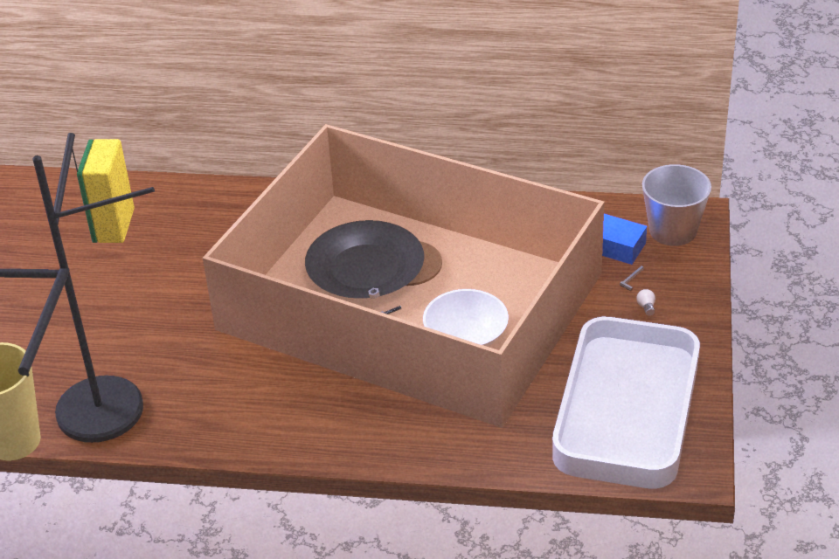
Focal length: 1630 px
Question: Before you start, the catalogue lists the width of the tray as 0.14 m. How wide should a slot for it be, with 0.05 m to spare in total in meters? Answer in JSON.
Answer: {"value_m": 0.19}

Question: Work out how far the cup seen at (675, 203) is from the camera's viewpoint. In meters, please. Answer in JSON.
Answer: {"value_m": 2.09}

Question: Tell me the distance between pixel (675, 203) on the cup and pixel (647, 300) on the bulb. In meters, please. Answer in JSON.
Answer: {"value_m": 0.19}

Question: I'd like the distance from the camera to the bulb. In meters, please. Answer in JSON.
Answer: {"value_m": 1.96}

